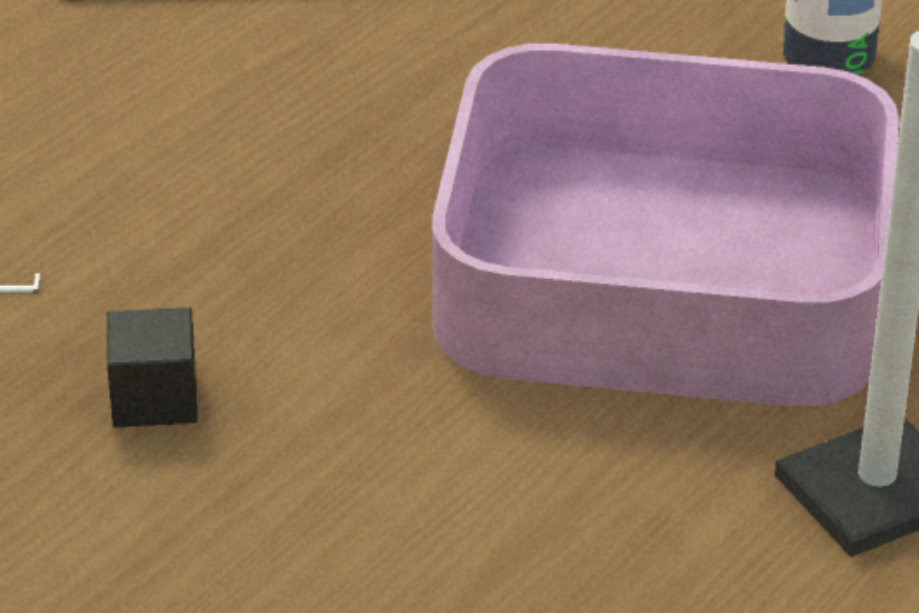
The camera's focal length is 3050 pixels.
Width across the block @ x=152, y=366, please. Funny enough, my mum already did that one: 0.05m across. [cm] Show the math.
True size = 5.0 cm, as given
Answer: 5.0 cm
